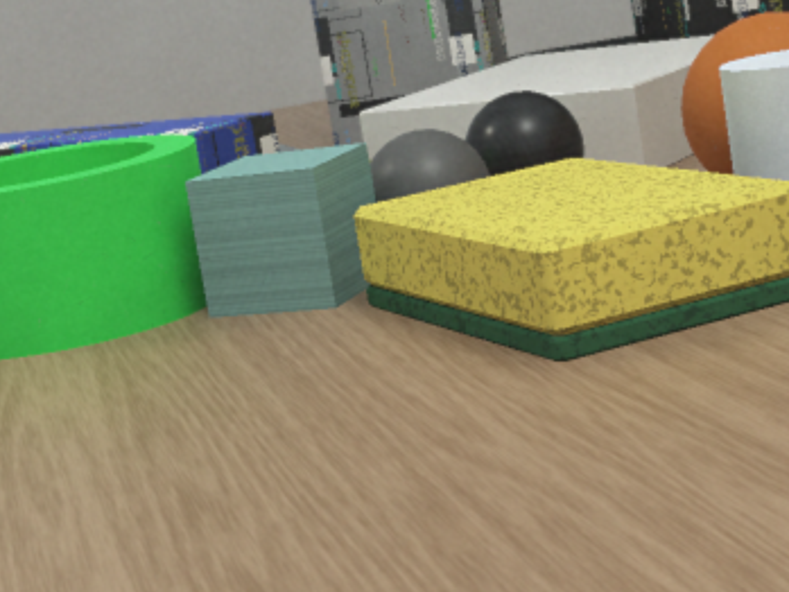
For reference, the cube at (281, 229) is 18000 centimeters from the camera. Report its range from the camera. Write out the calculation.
18000 centimeters can't be right, so I'll go by the picture.
Actual size ≈ 4.6 cm
Opposite edges: (197, 242), (354, 225)
Size in the image = √((354 − 197)² + (242 − 225)²) = 158 px
Focal length ≈ 2100 px
Depth = focal length × actual size ÷ size in the image = 2100 × 4.6 ÷ 158 = 61.1 cm
